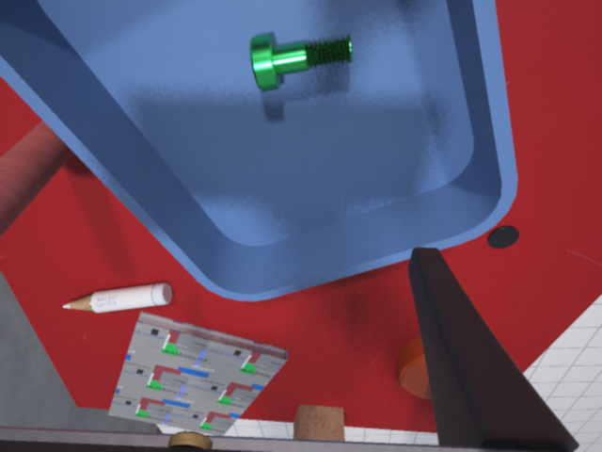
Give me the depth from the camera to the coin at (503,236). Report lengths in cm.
Roughly 25.3 centimetres from the viewpoint.
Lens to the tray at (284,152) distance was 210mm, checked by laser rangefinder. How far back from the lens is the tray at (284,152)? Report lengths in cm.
From what you told me, 21 centimetres.
